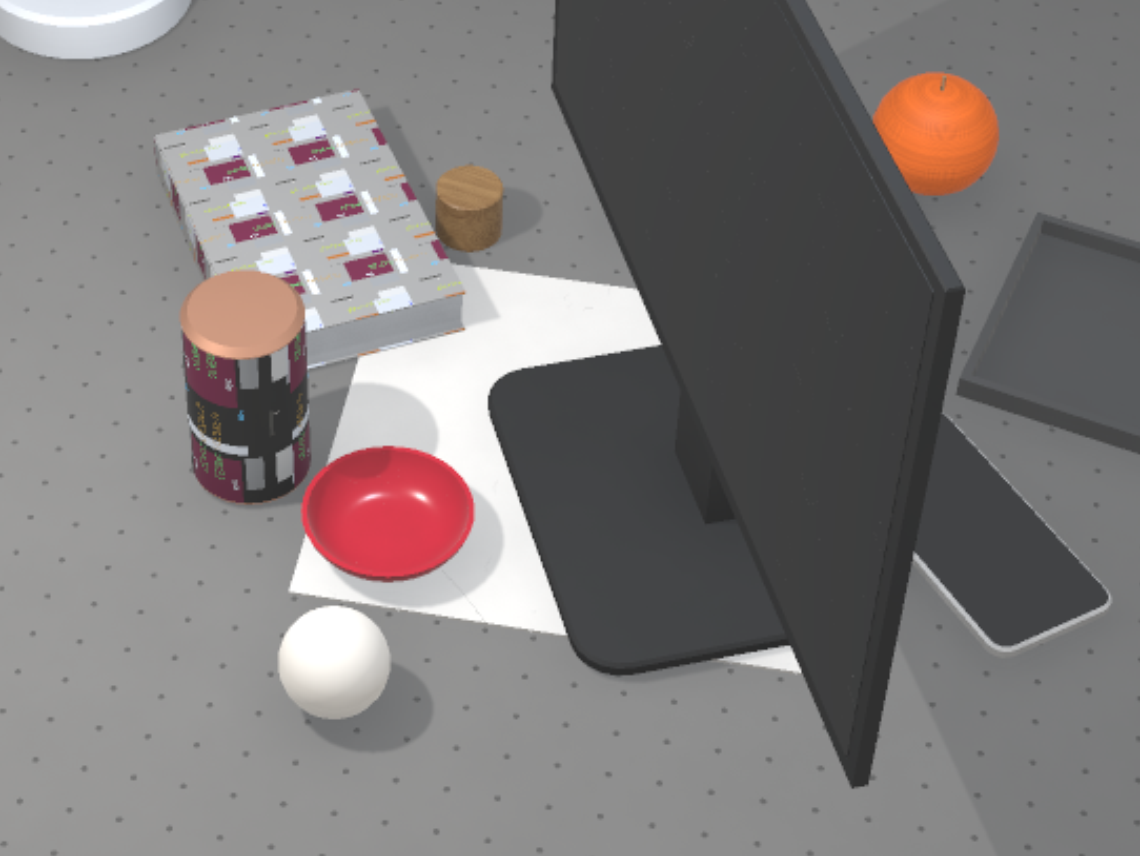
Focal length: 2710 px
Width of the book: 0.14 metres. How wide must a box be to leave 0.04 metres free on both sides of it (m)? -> 0.22 metres
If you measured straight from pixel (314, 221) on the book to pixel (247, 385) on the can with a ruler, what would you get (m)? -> about 0.21 metres
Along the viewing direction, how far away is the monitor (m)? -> about 1.3 metres
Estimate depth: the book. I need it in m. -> about 1.61 metres
